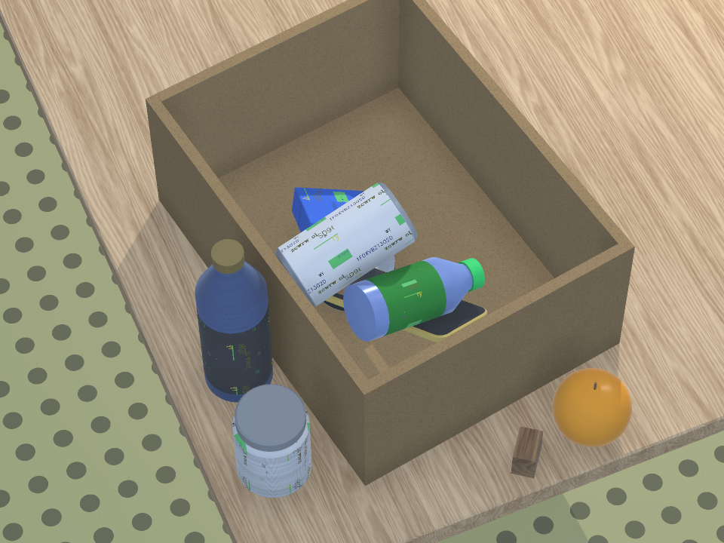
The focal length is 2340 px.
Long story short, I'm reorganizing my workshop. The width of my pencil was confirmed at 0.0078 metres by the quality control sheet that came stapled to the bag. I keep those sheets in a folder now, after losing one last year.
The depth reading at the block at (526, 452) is 2.23 metres.
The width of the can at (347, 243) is 0.06 metres.
